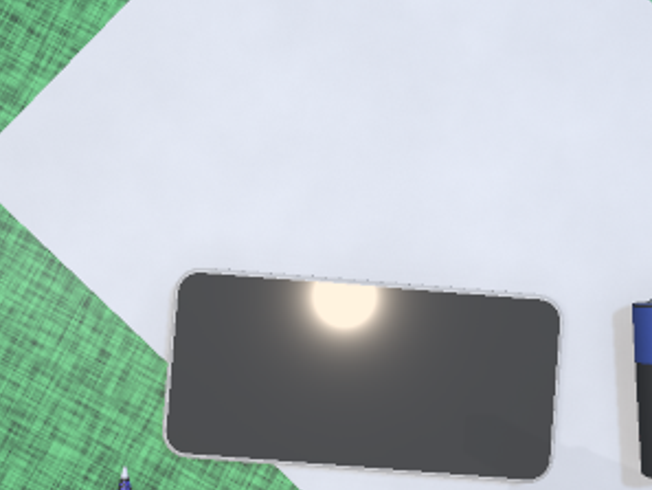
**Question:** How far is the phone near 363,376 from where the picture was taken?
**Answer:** 294 mm

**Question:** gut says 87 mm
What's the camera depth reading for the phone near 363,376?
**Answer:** 294 mm

